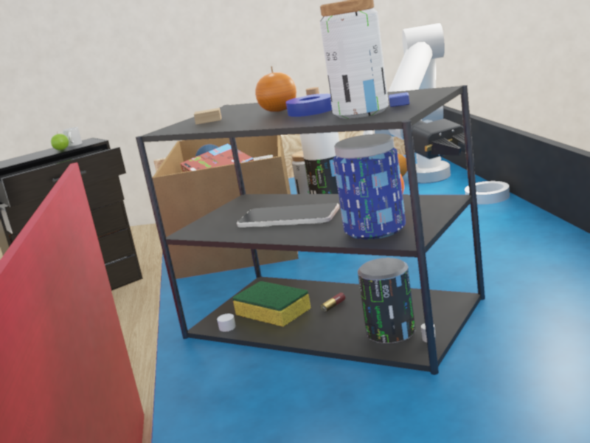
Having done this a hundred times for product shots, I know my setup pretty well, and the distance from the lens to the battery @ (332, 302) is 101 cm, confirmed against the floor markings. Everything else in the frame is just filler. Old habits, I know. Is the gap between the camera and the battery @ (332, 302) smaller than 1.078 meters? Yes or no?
Yes.
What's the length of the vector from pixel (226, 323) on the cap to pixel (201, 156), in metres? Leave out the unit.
0.434
